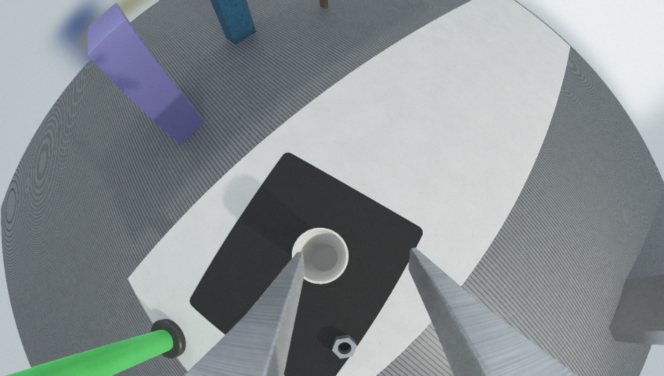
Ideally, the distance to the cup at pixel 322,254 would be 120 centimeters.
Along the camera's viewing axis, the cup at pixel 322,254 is 44 centimeters out.
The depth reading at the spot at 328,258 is 43 centimeters.
